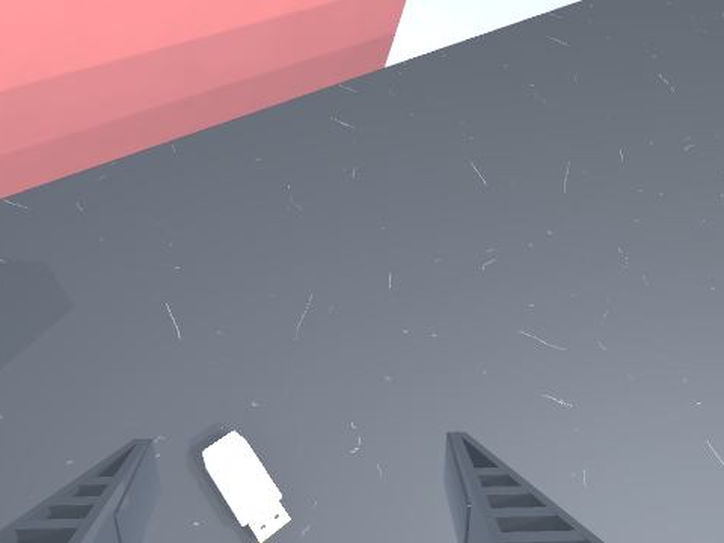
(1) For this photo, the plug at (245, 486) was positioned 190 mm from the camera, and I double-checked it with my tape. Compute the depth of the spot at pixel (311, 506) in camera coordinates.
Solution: approx. 198 mm
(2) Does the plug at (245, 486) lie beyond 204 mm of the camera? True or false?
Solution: false
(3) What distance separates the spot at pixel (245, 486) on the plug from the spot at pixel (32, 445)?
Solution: approx. 72 mm
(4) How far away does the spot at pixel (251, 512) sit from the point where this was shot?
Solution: approx. 187 mm
